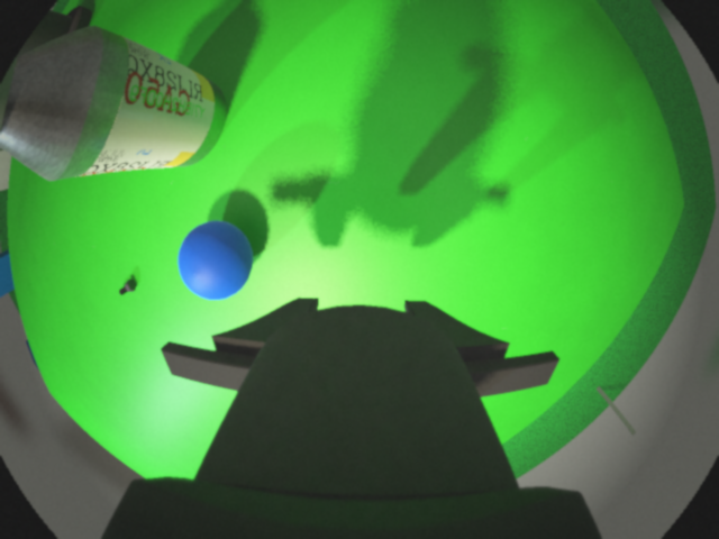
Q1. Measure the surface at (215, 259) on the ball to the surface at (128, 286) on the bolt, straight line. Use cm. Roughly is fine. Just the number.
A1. 12

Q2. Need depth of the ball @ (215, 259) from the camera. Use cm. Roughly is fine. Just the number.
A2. 10

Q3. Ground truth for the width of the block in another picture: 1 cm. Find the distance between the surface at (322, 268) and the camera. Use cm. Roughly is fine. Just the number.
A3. 15

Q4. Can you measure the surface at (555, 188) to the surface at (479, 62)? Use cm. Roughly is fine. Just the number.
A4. 10

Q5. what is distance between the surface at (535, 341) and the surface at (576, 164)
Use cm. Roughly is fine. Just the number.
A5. 15

